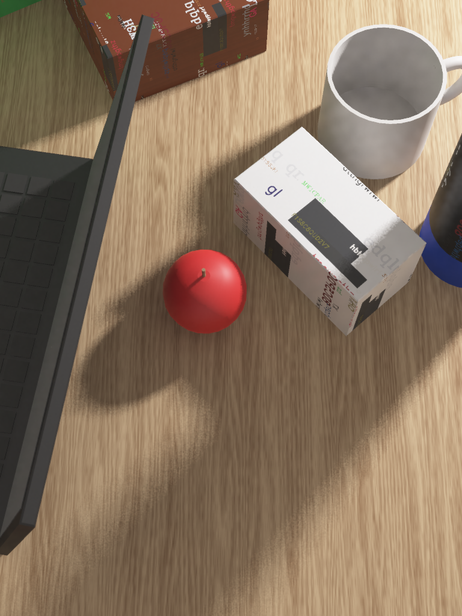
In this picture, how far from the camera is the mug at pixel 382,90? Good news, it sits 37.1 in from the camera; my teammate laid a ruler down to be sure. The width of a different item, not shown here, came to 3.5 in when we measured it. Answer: 37.1 in
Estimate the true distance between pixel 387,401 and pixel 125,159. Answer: 13.8 in
